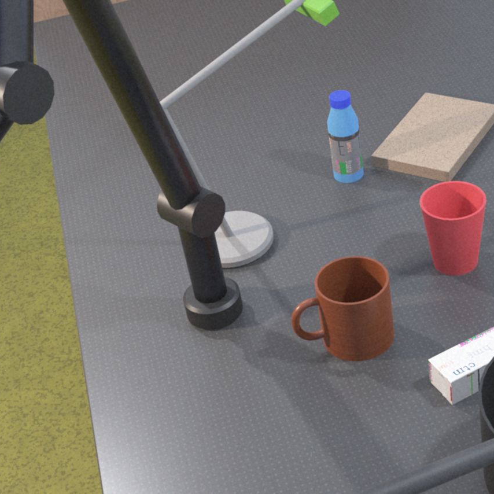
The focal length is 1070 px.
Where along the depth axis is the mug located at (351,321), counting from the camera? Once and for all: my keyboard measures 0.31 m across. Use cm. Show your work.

Physical span ~ 10.8 cm
Edge pixels: (315, 286), (393, 328)
Span in the image = sqrt((393 - 315)**2 + (328 - 286)**2) = 89 px
Distance = focal length * physical span / span in the image = 1070 * 10.8 / 89 = 129.8 cm
